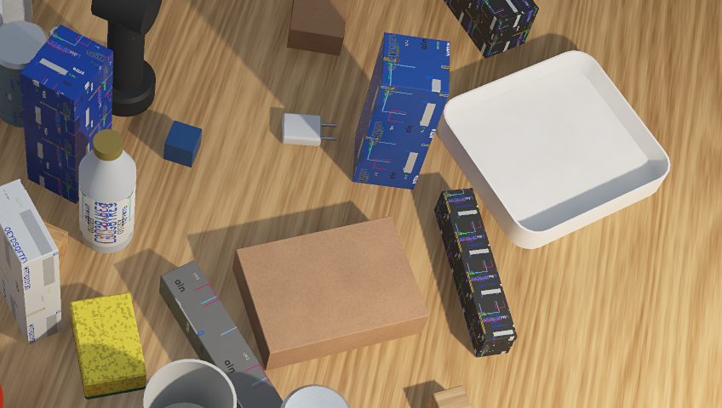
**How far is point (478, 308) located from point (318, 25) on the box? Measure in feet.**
roughly 1.4 feet

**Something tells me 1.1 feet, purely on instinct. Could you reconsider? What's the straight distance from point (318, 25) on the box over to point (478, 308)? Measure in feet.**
It's about 1.4 feet.

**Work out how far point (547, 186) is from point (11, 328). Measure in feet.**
Roughly 2.1 feet.

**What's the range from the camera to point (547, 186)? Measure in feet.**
It's about 5.6 feet away.

